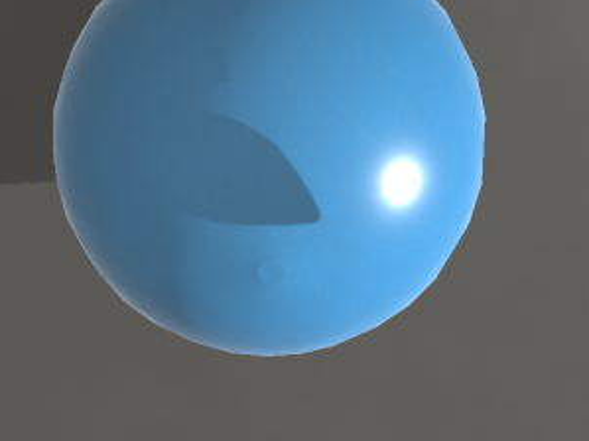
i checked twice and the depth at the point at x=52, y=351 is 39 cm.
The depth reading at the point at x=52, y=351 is 39 cm.
